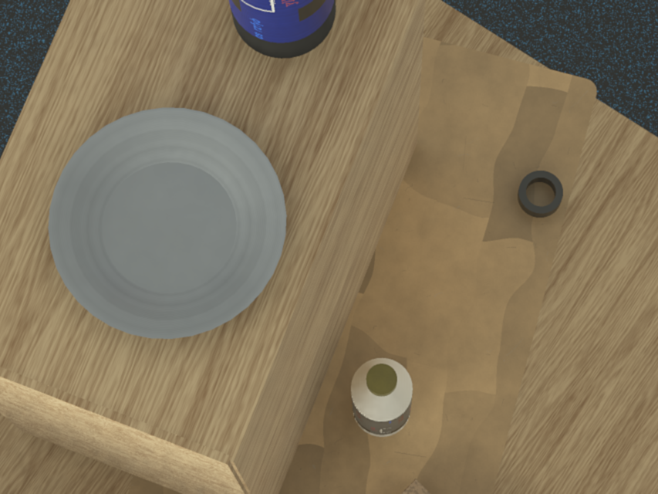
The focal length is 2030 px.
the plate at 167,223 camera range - 1.67 metres
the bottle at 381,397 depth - 1.97 metres
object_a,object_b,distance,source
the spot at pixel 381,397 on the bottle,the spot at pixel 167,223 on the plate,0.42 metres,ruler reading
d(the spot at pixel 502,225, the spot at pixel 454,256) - 0.07 metres
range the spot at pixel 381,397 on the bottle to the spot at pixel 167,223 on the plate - 0.42 metres
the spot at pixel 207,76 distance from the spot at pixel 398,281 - 0.56 metres
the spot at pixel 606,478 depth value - 2.27 metres
